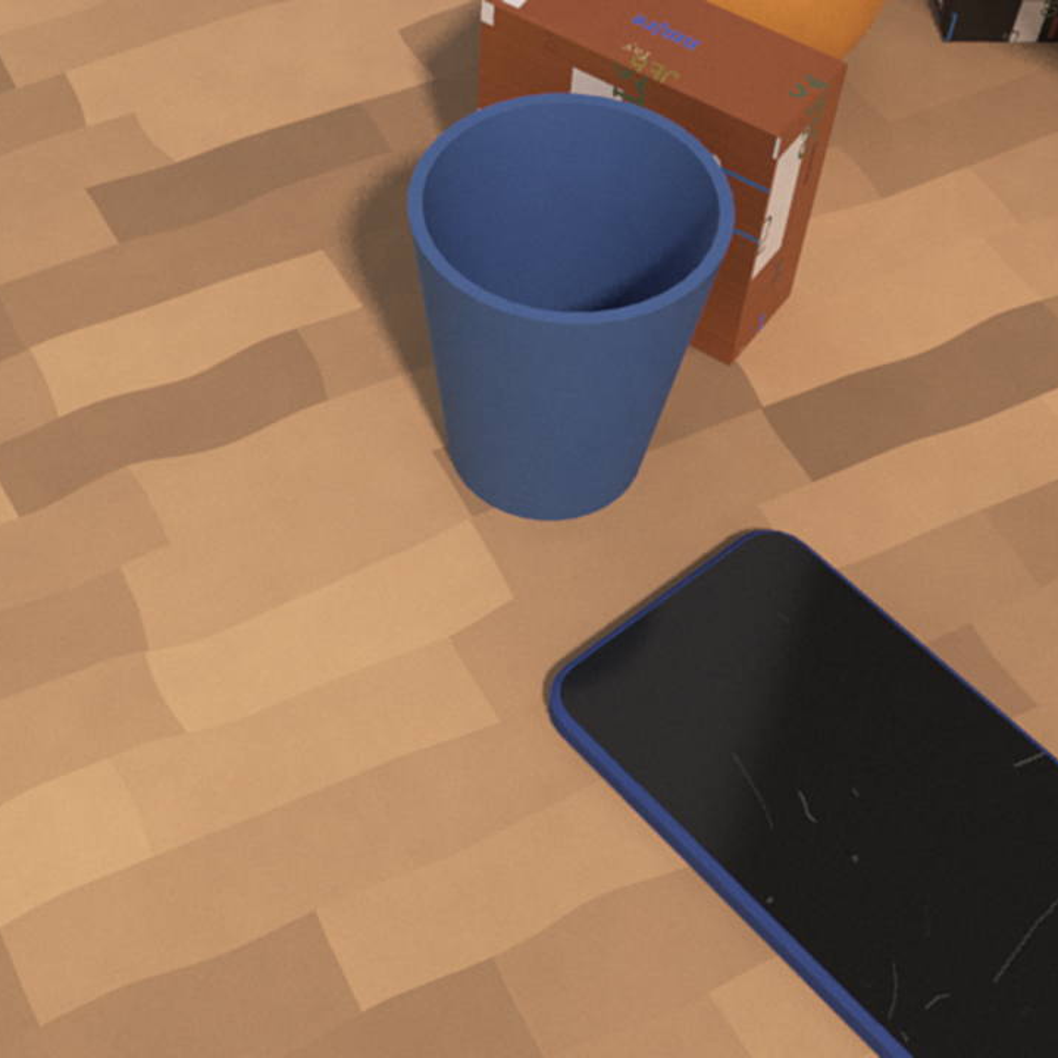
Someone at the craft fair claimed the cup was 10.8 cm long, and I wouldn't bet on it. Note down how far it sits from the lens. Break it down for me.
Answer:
True size ≈ 9.3 cm
Opposite edges: (463, 481), (613, 100)
Size in the image = √((613 − 463)² + (481 − 100)²) = 409 px
Focal length ≈ 1830 px
Depth = focal length × true size / size in the image = 1830 × 9.3 / 409 = 41.6 cm
